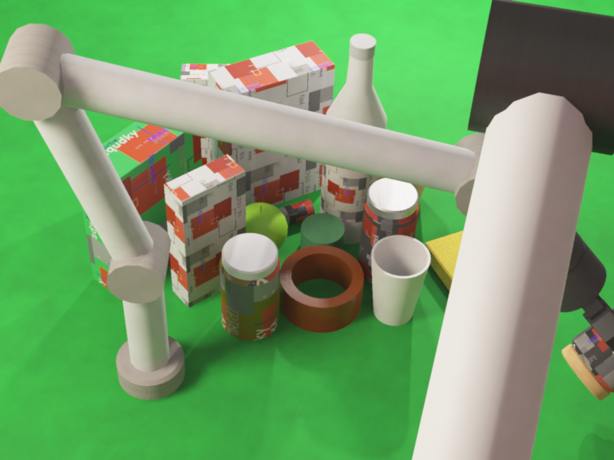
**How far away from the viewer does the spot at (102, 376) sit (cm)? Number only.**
126.1

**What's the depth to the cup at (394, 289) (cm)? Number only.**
127.3

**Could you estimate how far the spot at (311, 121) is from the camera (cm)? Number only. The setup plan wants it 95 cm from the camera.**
99.9

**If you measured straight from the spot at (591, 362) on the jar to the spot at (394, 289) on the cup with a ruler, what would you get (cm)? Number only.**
24.2

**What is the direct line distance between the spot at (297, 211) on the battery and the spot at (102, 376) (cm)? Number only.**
35

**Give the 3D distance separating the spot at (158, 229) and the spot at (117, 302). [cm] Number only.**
24.6

